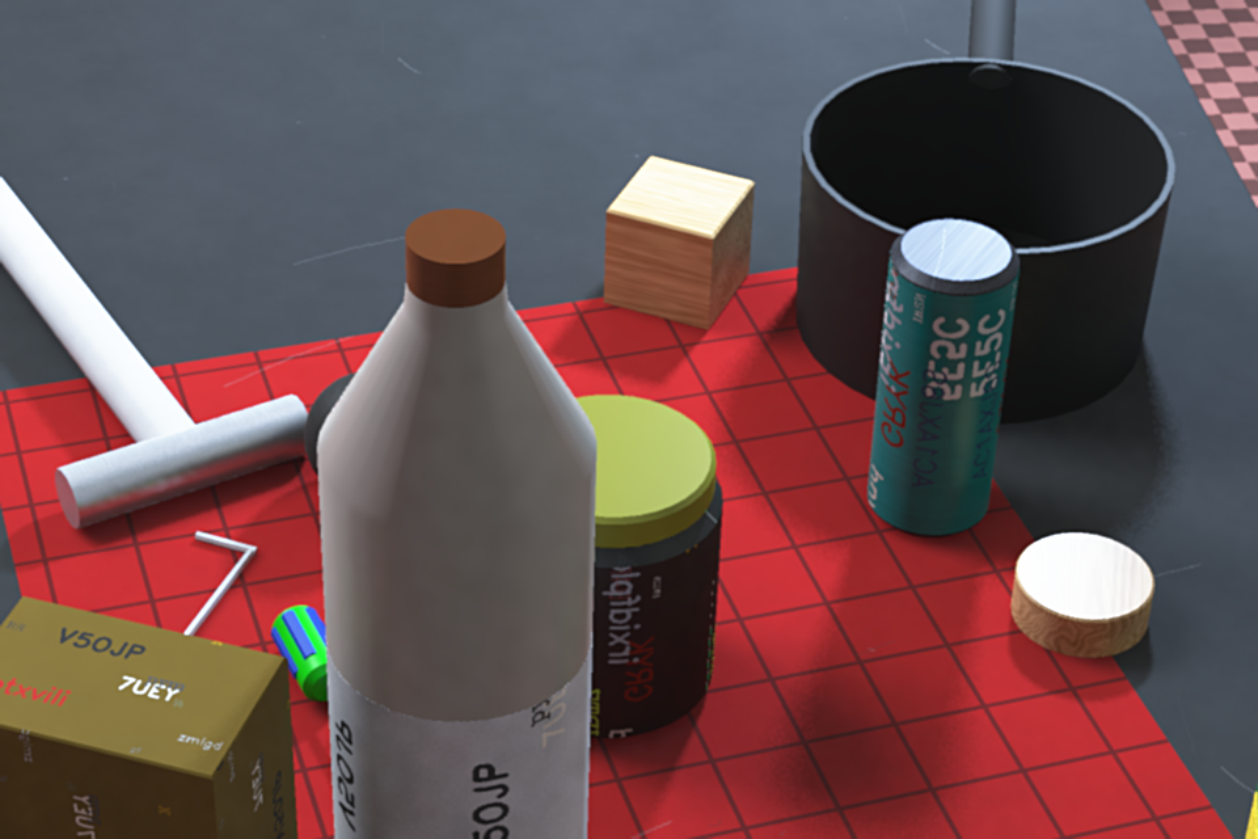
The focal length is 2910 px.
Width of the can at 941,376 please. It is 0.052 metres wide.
0.052 metres
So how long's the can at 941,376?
0.14 metres
